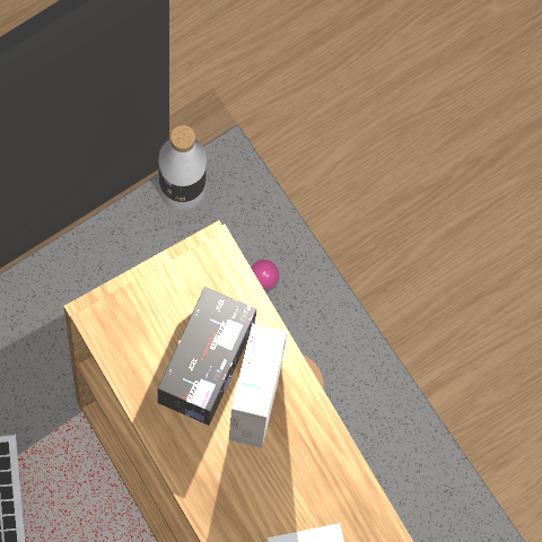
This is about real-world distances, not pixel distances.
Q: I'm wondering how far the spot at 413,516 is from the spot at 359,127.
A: 1.02 m
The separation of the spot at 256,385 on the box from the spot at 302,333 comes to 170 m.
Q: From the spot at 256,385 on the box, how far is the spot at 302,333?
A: It looks closer to 0.72 m, so I'd double-check that 170 m.
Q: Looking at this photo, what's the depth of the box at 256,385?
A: It's roughly 3.43 m from the lens.
